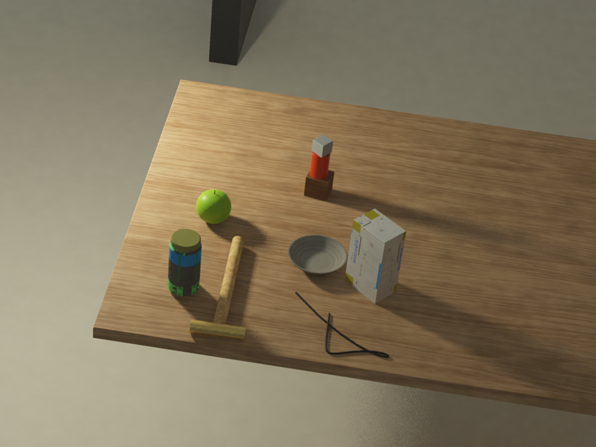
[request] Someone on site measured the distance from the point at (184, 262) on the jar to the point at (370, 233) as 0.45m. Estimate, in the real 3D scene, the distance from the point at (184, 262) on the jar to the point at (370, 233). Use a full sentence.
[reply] Measured in 3D, the distance from the point at (184, 262) on the jar to the point at (370, 233) is 0.45m.
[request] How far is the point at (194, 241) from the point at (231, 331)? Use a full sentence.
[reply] Between the point at (194, 241) and the point at (231, 331), the distance is 0.23m.
